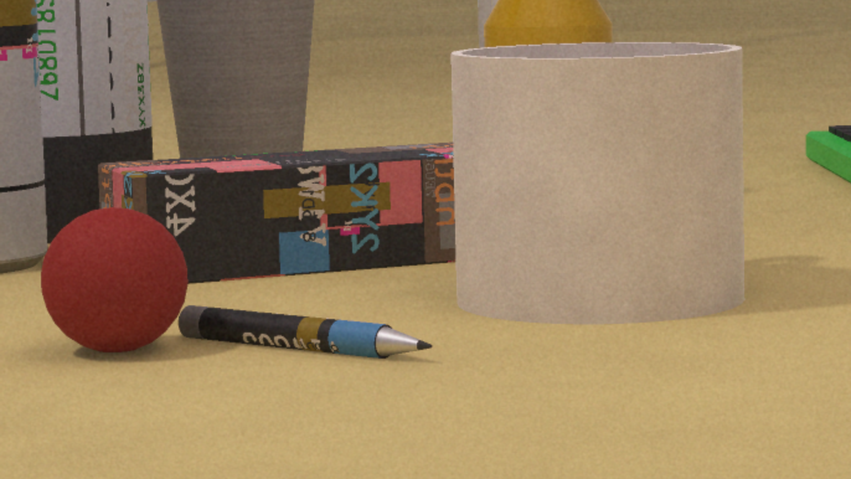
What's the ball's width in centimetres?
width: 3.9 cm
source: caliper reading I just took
3.9 cm
